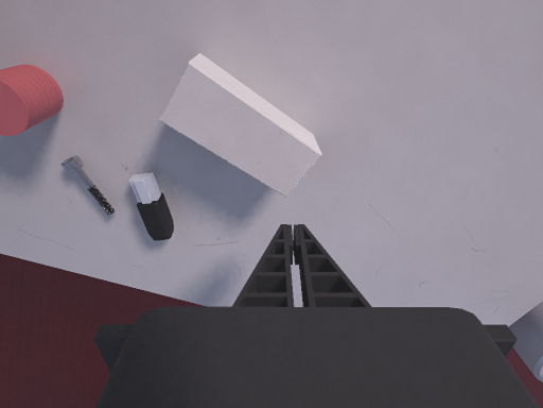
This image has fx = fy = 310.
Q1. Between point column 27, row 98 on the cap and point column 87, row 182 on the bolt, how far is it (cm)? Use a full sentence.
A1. The straight-line distance between point column 87, row 182 on the bolt and point column 27, row 98 on the cap is 5.3 centimeters.

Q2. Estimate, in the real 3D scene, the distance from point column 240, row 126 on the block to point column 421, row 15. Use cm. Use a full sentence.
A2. The Euclidean distance from point column 240, row 126 on the block to point column 421, row 15 measures 9.8 centimeters.

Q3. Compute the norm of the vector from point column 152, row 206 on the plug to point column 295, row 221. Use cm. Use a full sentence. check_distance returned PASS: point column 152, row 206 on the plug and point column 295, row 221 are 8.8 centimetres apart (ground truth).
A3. The direct distance between point column 152, row 206 on the plug and point column 295, row 221 works out to 8.8 centimeters.

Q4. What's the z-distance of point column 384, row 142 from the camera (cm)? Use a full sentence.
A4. The distance between the lens and point column 384, row 142 is 17.3 centimeters.

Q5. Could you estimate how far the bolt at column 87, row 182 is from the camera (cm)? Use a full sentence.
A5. The distance from the camera to the bolt at column 87, row 182 is 17.1 centimeters.

